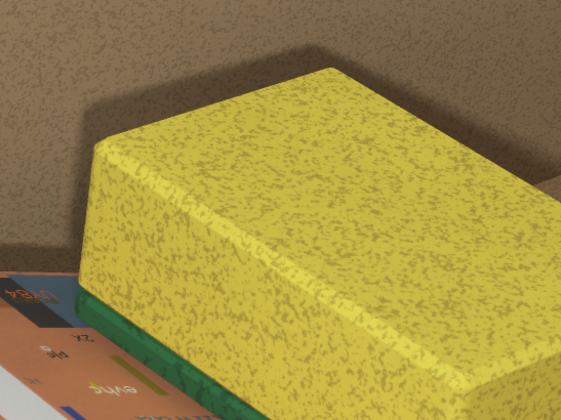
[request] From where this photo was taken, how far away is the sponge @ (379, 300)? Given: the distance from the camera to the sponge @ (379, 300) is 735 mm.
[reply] 735 mm
